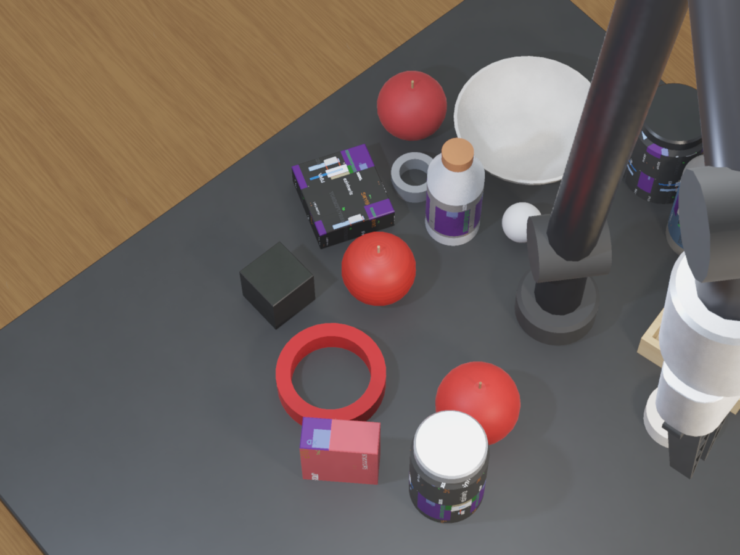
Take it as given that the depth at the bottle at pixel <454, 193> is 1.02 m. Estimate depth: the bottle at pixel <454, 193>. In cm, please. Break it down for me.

Depth = 102.0 cm (your figure)
No estimate is needed, so the answer is 102.0 cm.
